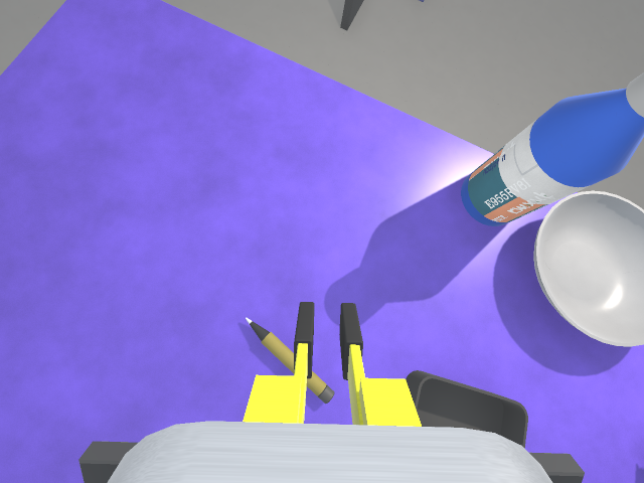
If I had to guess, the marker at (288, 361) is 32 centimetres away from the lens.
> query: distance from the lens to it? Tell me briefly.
29.8 centimetres from the camera.
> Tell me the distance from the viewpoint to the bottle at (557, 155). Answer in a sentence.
I'd say 24.2 centimetres.
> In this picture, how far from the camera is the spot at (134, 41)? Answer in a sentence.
It's roughly 37.3 centimetres from the lens.
